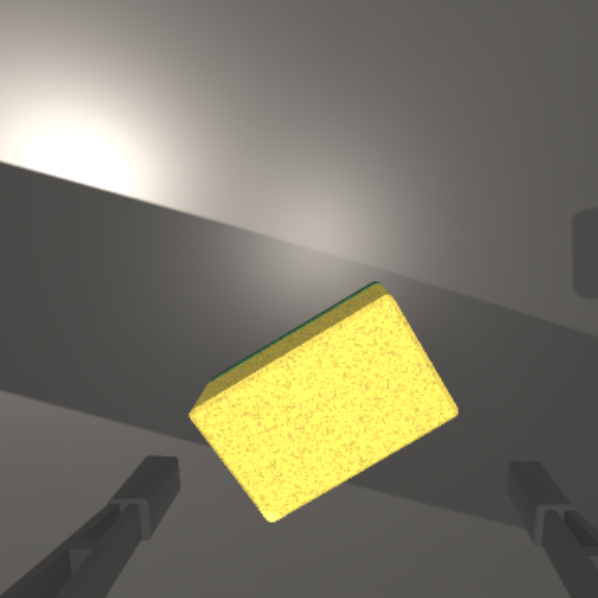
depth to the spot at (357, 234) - 18.5 cm
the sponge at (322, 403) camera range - 16.5 cm
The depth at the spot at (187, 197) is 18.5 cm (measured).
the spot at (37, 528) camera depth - 22 cm
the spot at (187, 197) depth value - 18.5 cm
